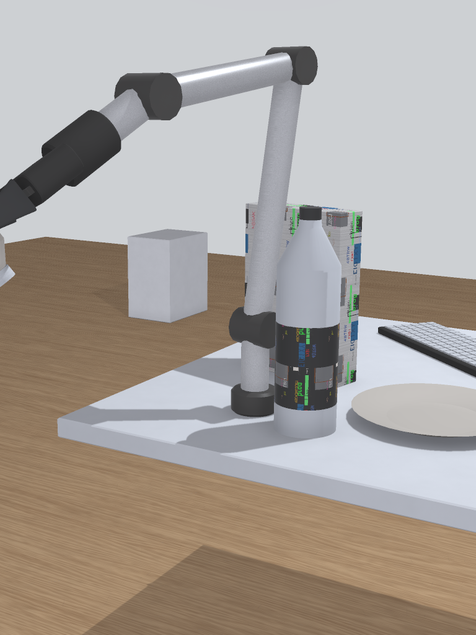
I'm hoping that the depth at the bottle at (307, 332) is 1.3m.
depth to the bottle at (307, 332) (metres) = 1.26
